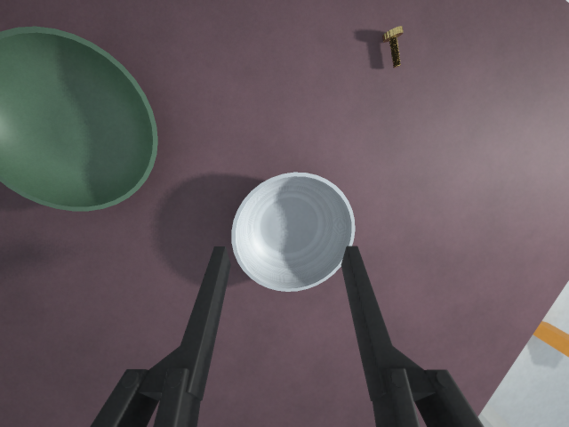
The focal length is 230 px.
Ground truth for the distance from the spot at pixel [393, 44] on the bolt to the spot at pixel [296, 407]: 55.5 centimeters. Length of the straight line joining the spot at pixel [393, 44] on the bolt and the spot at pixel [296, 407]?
55.5 centimeters
